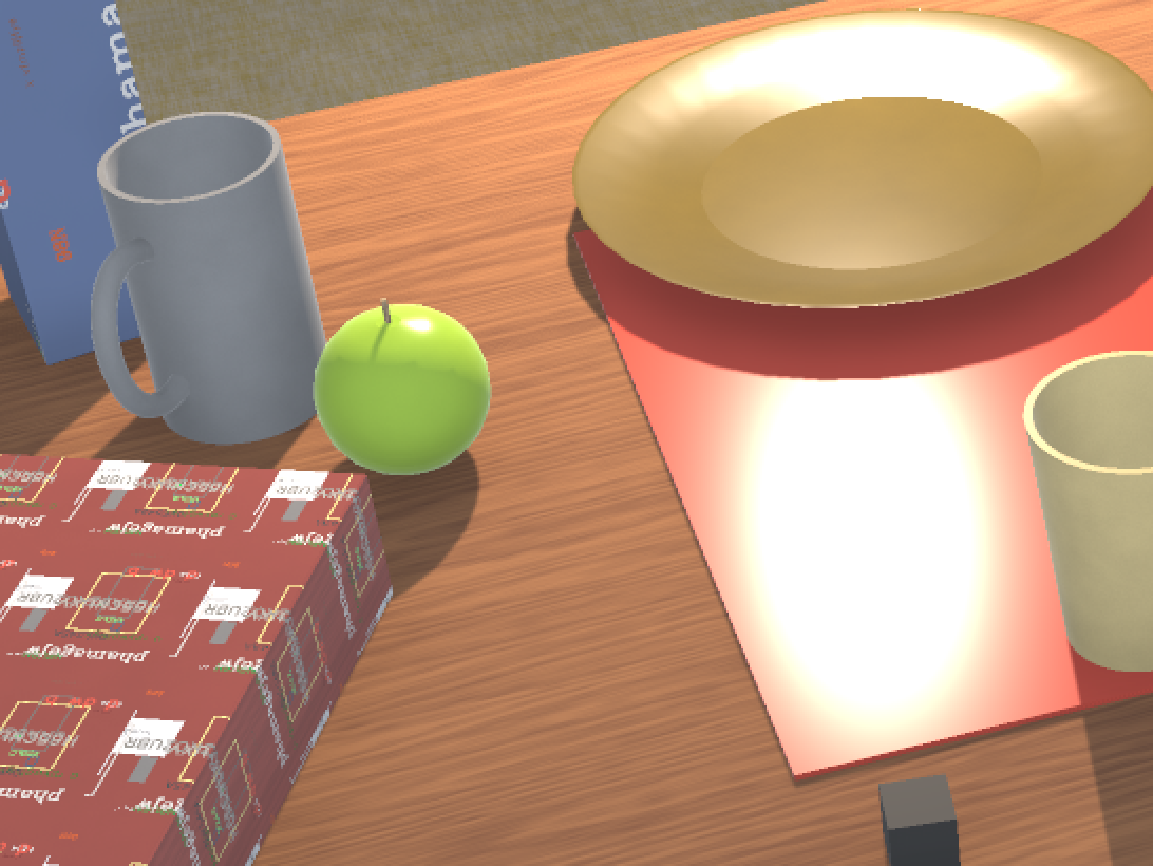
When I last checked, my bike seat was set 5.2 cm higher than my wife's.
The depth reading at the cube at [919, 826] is 93.1 cm.
